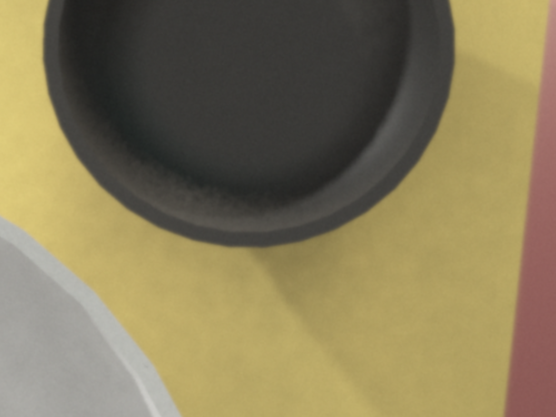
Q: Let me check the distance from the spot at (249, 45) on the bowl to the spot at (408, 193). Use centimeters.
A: 4.2 cm
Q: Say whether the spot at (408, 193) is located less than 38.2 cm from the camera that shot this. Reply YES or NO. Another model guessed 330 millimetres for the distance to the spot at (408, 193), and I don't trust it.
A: NO
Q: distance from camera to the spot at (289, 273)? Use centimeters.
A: 49.3 cm
